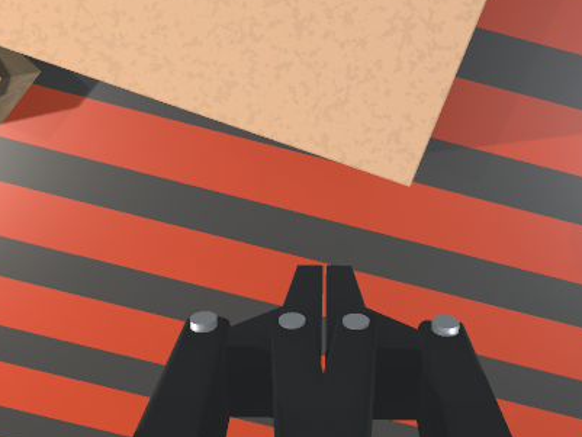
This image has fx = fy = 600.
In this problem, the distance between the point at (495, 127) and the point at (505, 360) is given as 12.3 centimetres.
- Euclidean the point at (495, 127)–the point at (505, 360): 12.3 centimetres
